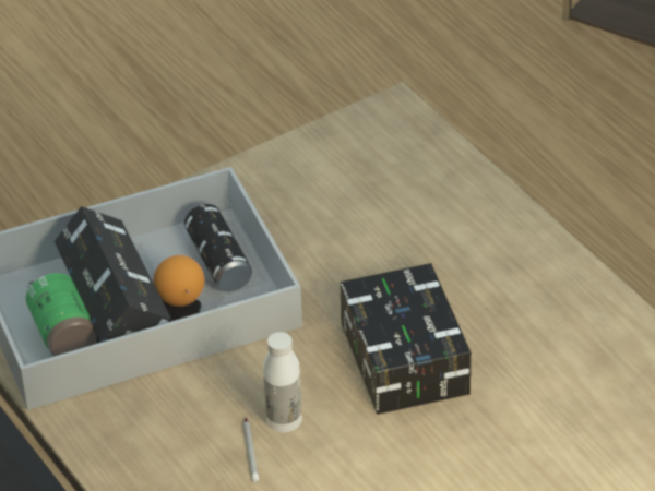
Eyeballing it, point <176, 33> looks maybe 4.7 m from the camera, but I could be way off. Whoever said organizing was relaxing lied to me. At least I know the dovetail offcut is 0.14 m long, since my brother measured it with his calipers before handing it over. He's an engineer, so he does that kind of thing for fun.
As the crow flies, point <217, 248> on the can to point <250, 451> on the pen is 0.3 m.
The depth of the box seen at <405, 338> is 3 m.
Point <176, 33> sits 5 m from the camera.
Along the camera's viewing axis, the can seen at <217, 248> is 3.2 m out.
